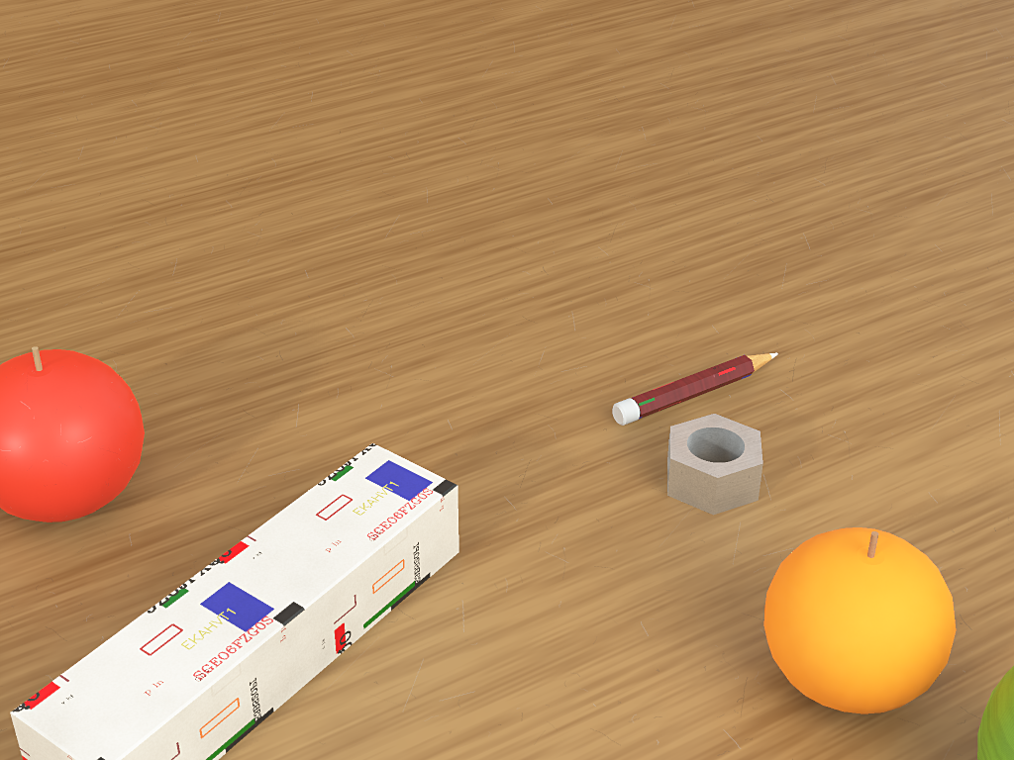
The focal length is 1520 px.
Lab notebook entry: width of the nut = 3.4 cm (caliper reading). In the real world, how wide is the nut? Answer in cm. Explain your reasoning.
Real span ≈ 3.4 cm, as given
So the width is 3.4 cm.
